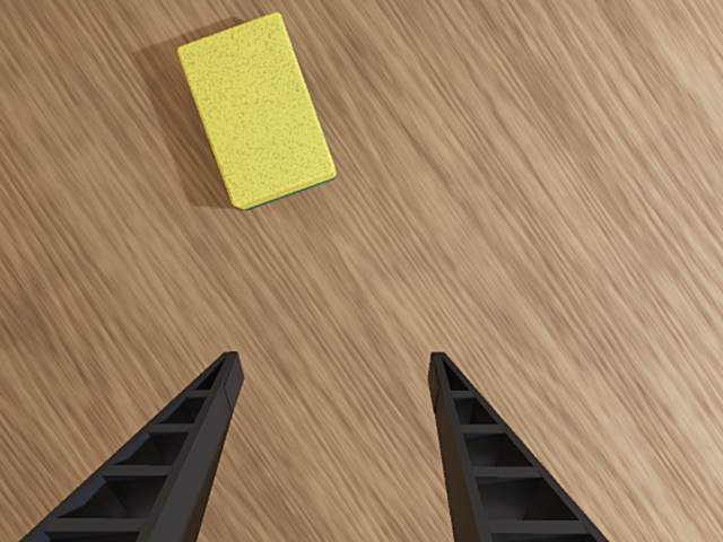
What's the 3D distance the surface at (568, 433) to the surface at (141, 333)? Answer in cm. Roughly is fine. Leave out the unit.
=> 32
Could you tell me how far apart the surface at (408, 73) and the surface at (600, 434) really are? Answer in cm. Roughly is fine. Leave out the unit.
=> 29
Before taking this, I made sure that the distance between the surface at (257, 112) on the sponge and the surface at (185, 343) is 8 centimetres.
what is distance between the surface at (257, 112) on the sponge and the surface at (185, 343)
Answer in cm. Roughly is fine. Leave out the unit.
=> 8
